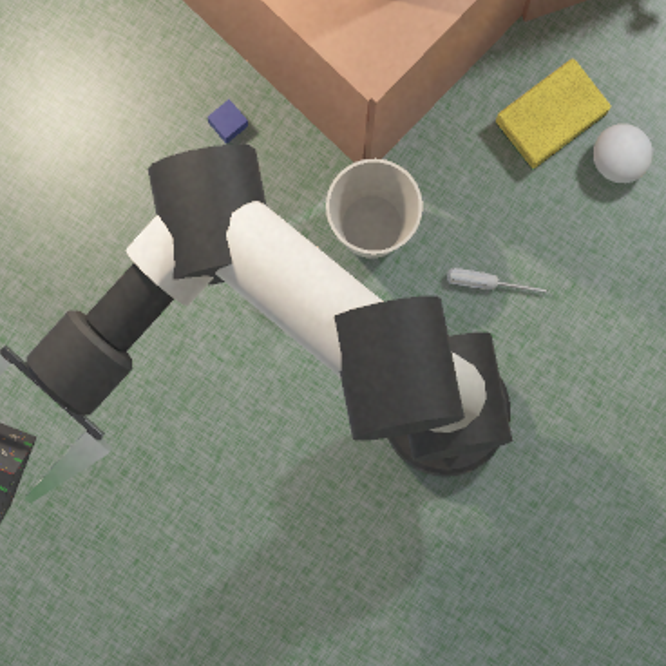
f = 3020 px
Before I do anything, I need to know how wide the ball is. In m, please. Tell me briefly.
0.05 m wide.
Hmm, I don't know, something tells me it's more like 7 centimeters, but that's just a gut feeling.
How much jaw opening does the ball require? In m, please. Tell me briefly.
0.05 m or so.
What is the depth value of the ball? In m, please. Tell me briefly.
About 2.86 m from the camera.
